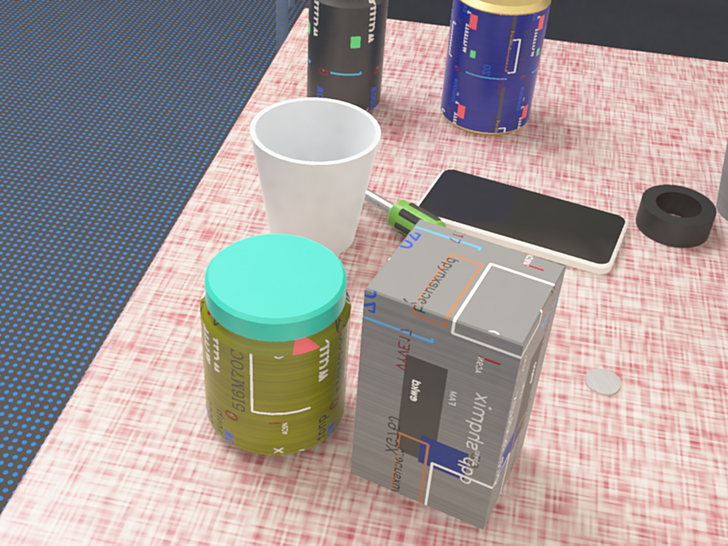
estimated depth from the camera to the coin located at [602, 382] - 56.4 centimeters.
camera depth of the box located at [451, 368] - 42.7 centimeters.
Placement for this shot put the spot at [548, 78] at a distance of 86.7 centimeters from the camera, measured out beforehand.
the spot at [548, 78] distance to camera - 86.7 centimeters.
